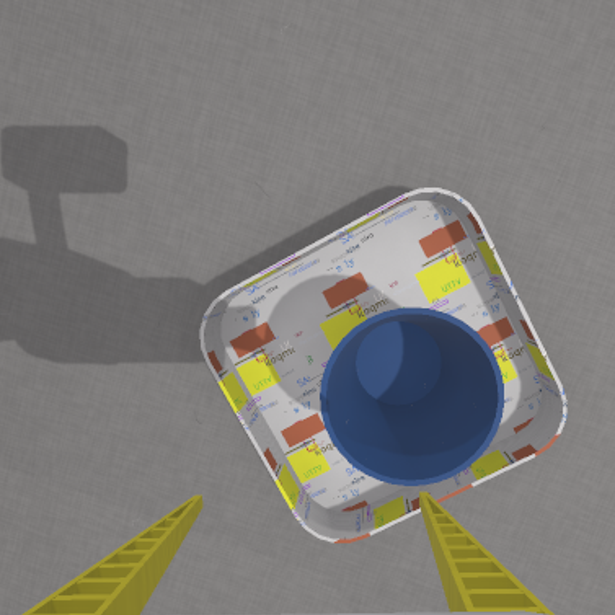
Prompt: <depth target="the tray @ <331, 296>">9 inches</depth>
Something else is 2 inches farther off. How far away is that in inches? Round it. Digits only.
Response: 11

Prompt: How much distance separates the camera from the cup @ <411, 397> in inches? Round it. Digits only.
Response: 9

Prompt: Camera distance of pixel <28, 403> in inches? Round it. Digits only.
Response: 10

